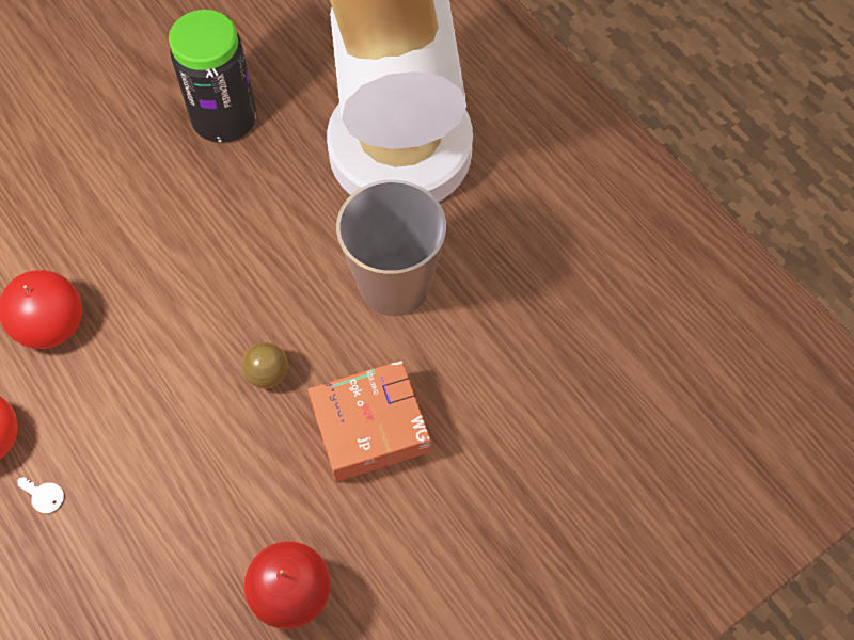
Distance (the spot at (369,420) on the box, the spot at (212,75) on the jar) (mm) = 341
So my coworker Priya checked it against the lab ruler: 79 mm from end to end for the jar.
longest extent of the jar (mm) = 79
